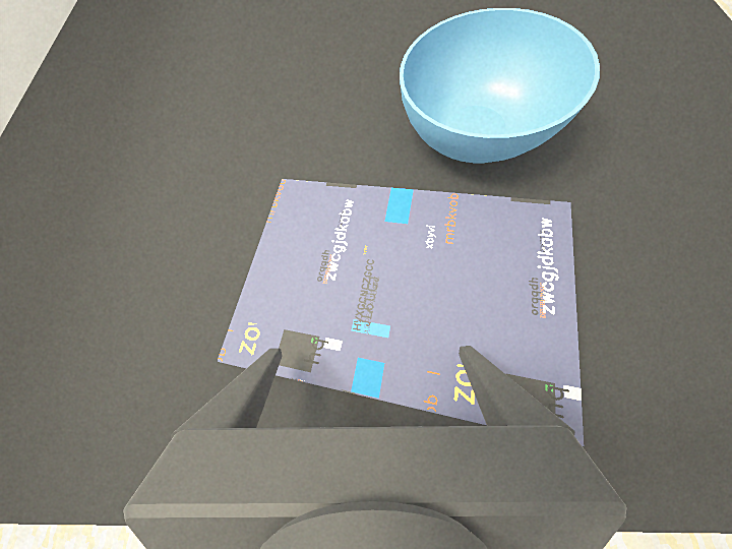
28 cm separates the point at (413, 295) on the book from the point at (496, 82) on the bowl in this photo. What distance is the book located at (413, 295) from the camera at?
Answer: 22.7 cm from the camera.
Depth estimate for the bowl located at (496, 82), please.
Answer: 30.4 cm from the camera.
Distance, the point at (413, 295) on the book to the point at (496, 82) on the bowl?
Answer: 28 cm
